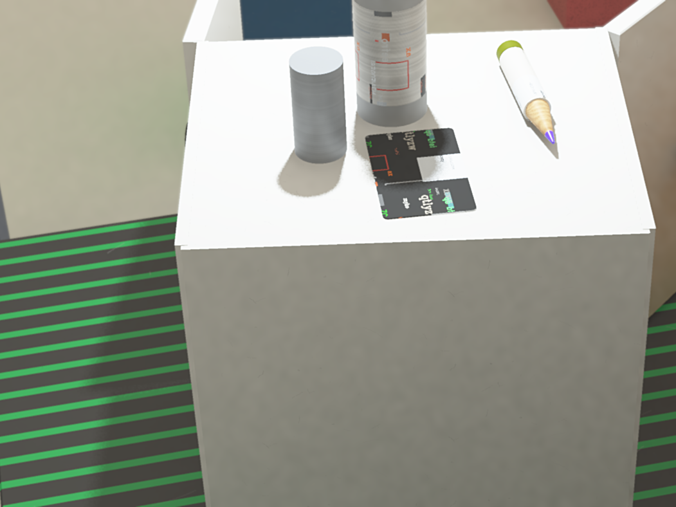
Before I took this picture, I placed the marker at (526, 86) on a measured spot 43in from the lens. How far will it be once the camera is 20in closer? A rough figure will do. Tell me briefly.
That would be 23in.
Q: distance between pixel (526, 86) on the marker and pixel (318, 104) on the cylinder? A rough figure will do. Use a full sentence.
Measured point to point, pixel (526, 86) on the marker and pixel (318, 104) on the cylinder are 5in apart.
